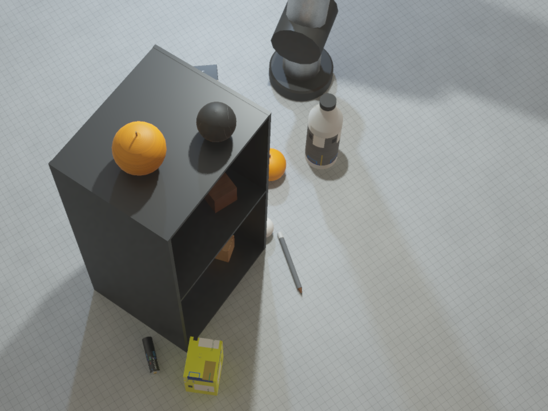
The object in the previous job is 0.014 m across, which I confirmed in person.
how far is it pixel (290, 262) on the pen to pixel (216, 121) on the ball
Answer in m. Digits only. 0.53
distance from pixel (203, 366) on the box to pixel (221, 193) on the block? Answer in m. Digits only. 0.3
